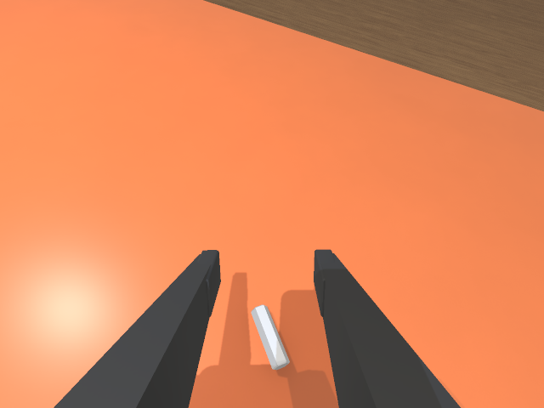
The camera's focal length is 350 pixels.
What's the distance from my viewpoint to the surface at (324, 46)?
~402 mm

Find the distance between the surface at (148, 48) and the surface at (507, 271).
~380 mm

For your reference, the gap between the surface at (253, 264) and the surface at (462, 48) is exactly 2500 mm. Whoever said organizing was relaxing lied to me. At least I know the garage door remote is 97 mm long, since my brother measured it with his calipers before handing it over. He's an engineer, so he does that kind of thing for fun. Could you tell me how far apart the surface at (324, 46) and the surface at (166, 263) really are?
~343 mm

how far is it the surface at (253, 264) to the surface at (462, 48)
2500 mm

